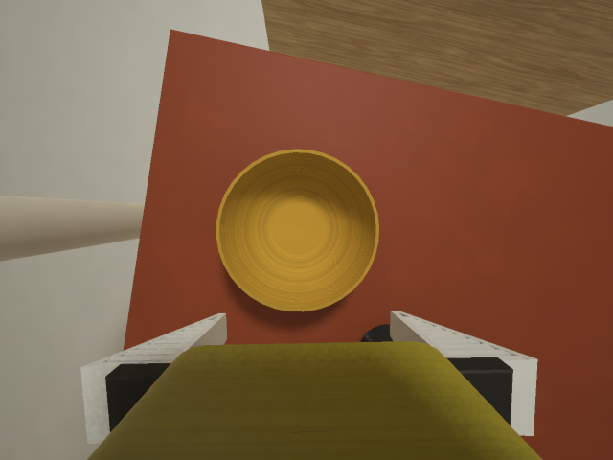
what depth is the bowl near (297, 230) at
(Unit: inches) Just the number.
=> 11.2
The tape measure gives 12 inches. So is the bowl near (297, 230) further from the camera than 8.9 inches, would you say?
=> Yep
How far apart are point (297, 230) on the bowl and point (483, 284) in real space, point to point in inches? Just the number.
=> 9.6
